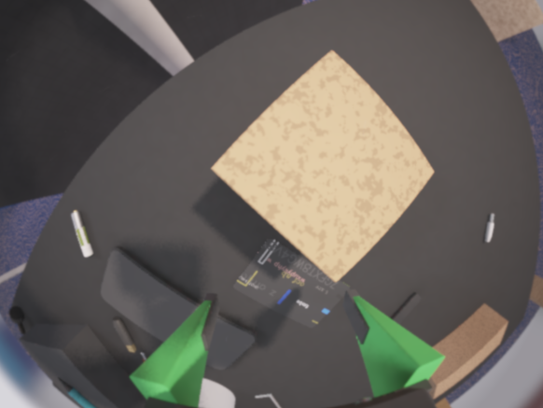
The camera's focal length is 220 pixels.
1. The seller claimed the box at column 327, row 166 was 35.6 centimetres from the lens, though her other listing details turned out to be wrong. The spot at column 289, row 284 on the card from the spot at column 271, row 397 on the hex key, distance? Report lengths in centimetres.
The direct distance between the spot at column 289, row 284 on the card and the spot at column 271, row 397 on the hex key works out to 18.2 centimetres.
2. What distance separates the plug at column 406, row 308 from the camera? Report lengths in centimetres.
The plug at column 406, row 308 has a depth from the camera of 17.2 centimetres.
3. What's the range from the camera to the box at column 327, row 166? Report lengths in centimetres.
Measured from the camera, the box at column 327, row 166 is 9.1 centimetres away.
